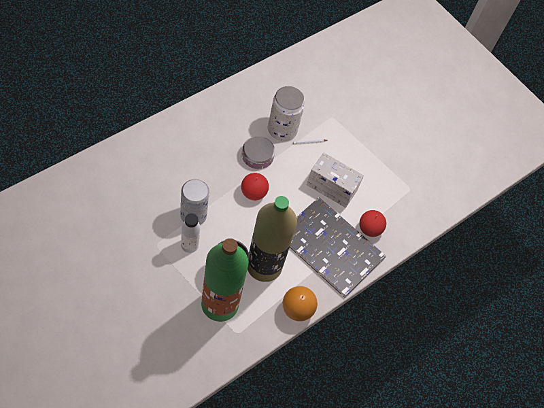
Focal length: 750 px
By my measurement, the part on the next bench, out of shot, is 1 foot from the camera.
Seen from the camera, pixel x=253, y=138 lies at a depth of 6.4 feet.
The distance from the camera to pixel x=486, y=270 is 9.1 feet.
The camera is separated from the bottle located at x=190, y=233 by 5.6 feet.
